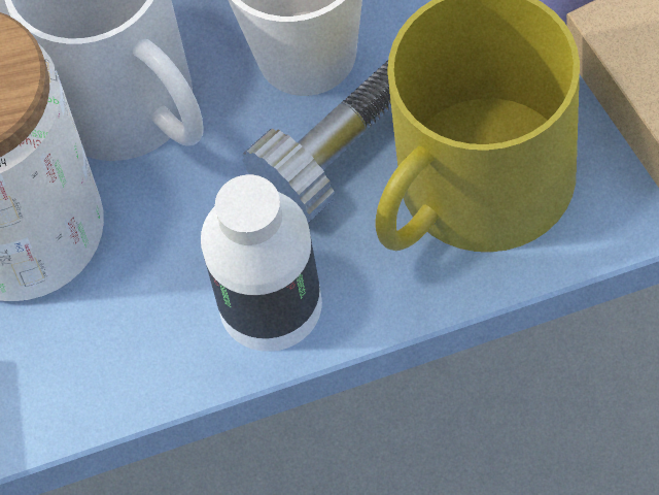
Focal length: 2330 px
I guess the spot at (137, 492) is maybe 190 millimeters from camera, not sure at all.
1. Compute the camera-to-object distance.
1993 millimeters
